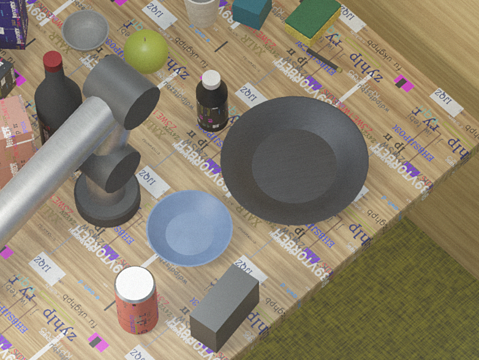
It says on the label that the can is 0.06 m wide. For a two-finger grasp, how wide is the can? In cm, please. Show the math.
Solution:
Actual size = 6.0 cm (given)
Answer: 6.0 cm
